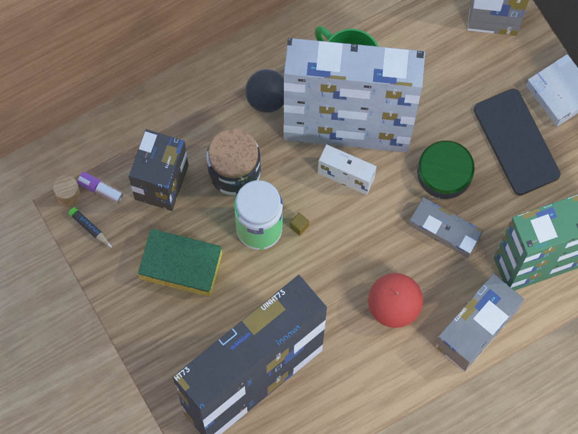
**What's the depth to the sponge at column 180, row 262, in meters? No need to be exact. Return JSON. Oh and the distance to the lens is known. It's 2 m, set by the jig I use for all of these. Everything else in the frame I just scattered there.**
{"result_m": 2}

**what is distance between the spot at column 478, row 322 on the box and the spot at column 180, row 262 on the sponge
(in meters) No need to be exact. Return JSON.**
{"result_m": 0.3}

